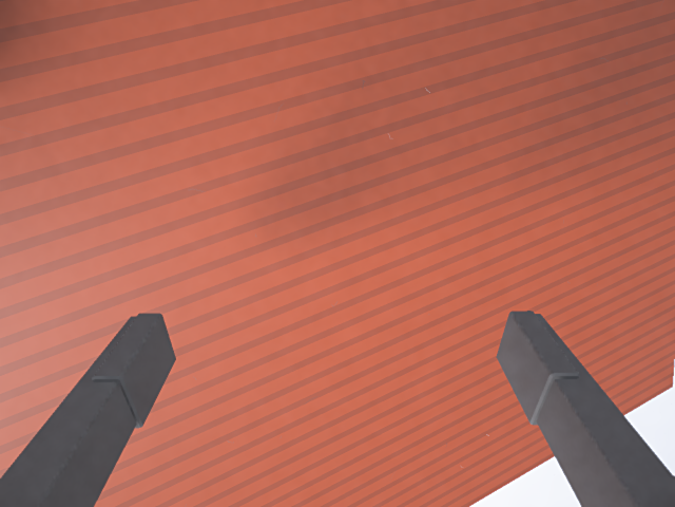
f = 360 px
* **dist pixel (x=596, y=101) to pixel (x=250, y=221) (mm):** 195
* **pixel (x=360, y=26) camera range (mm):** 151
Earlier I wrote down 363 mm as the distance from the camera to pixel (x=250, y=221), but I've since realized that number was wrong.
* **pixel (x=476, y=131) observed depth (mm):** 180
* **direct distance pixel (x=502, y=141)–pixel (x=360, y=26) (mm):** 91
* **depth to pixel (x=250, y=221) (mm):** 158
